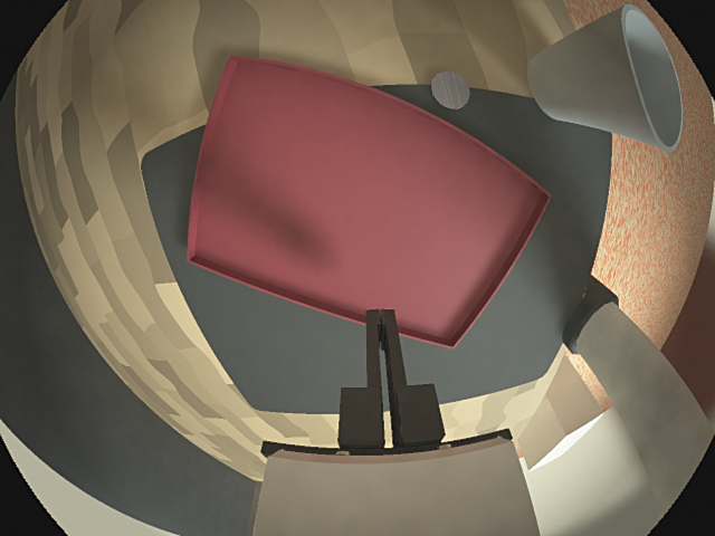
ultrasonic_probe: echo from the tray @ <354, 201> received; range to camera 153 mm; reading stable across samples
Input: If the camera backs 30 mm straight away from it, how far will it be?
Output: That would be 183 mm.
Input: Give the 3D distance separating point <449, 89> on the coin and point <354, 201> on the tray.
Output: I get 98 mm.
